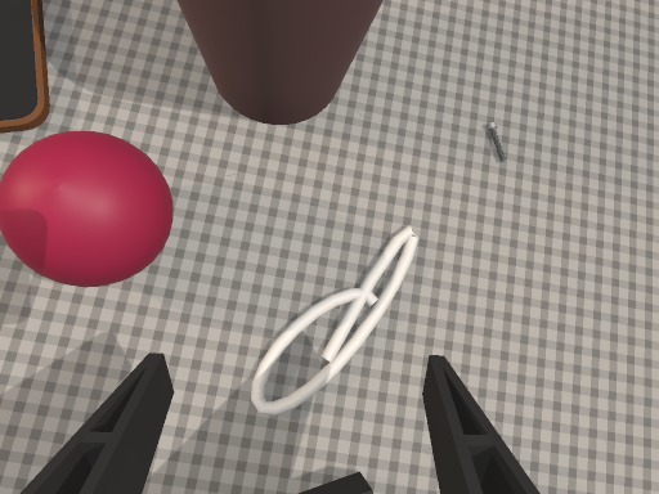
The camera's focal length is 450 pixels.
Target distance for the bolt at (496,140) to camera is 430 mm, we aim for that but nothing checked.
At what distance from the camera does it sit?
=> 221 mm.
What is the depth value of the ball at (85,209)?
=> 139 mm.
